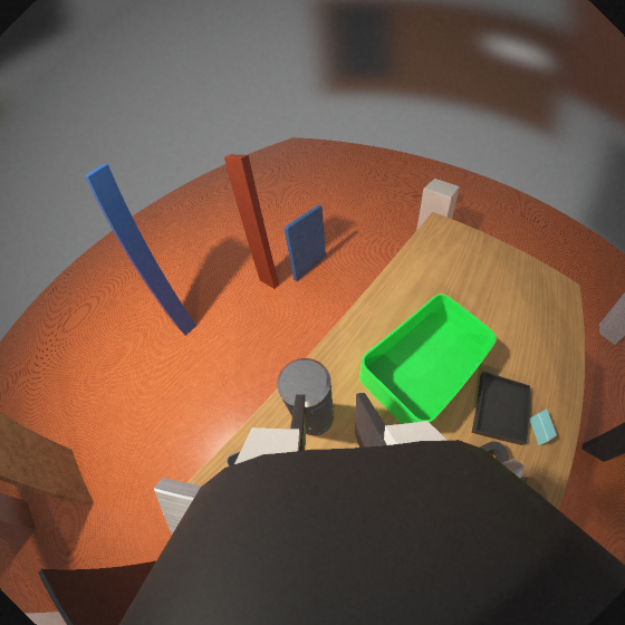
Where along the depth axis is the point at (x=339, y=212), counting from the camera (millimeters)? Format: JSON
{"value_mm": 2438}
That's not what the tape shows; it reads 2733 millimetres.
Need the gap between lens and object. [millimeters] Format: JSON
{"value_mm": 2733}
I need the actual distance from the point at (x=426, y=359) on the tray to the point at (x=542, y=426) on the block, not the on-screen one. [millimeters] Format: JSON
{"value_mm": 257}
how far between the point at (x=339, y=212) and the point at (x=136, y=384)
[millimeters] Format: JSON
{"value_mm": 2579}
